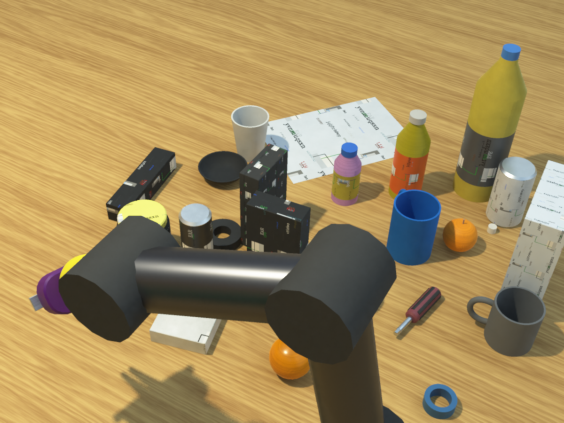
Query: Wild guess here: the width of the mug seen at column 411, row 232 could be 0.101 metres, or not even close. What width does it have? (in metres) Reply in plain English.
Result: It measures about 0.078 metres.
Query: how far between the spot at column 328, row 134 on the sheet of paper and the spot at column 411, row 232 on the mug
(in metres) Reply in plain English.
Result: It comes to 0.403 metres.
